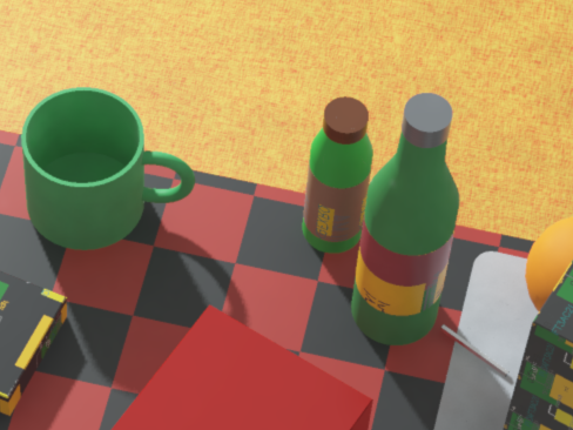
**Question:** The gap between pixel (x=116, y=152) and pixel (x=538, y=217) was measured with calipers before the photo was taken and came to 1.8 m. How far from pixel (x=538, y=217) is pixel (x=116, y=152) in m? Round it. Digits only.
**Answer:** 1.8

